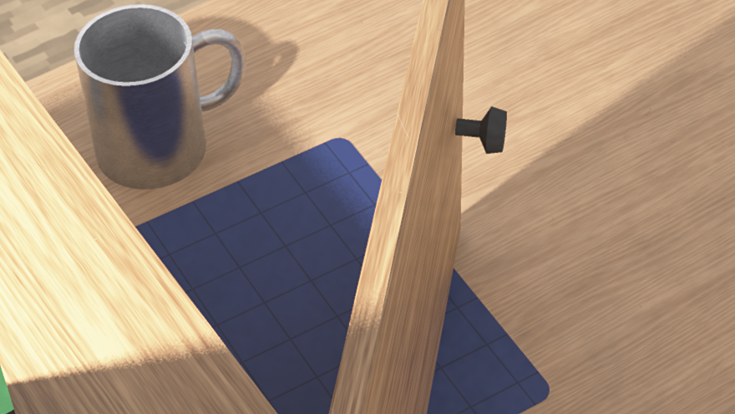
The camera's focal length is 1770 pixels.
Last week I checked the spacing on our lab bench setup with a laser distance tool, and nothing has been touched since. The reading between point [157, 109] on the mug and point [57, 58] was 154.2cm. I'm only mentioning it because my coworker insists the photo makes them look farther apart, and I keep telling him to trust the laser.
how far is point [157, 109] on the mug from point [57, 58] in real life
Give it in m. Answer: 1.542 meters
